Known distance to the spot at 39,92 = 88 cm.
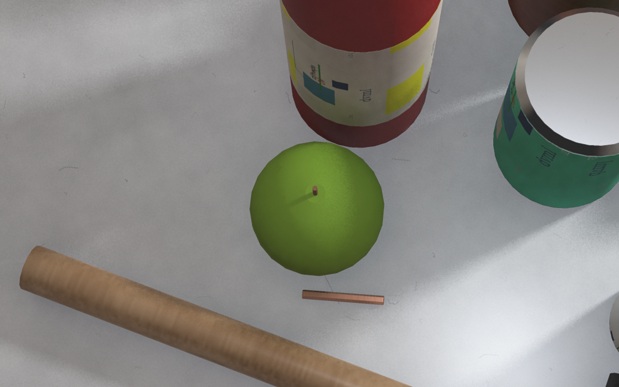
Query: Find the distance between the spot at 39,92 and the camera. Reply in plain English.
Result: Based on your figure, 88 cm.
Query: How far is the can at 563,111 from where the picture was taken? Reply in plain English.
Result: 73.1 cm.
